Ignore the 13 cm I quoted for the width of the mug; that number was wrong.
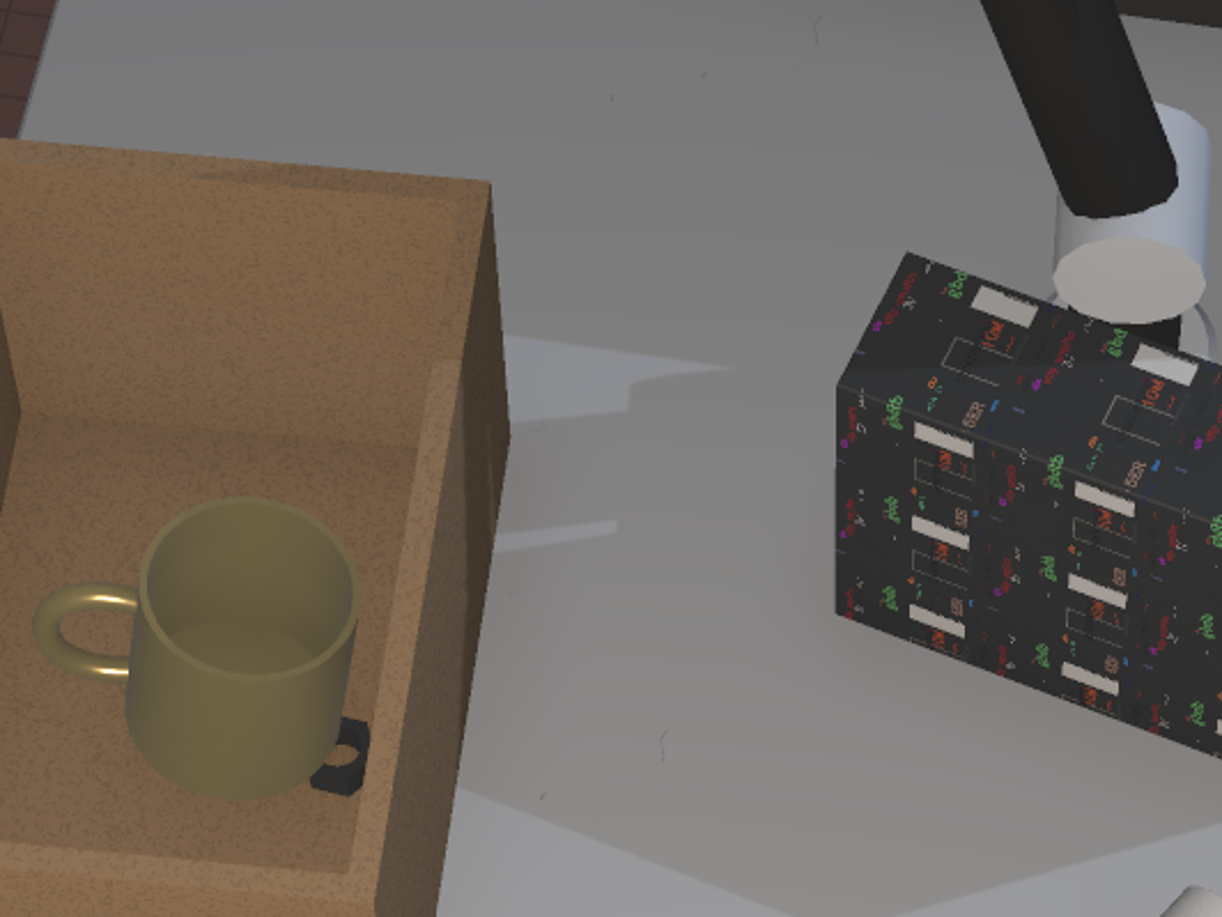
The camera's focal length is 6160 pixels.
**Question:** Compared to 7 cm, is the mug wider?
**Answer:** Yep

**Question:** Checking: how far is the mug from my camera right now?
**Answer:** ~231 cm

